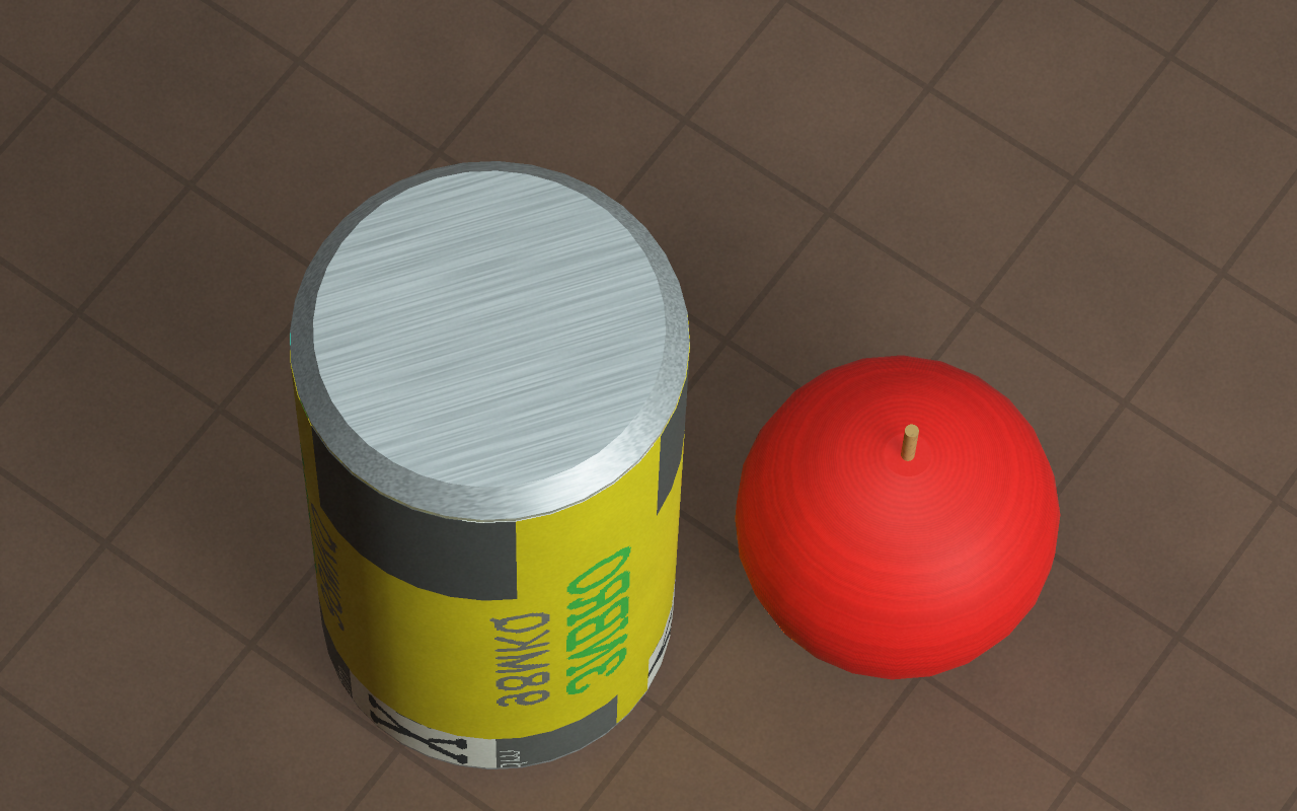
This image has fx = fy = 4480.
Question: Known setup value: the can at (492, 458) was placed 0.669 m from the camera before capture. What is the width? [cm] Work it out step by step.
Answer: Distance from the camera ~ 66.9 cm (given)
Endpoints: (303, 465), (682, 465)
Span in pixels = 682 - 303 = 379 px
Actual span = distance from the camera * span in pixels / focal length = 66.9 * 379 / 4480 = 5.7 cm
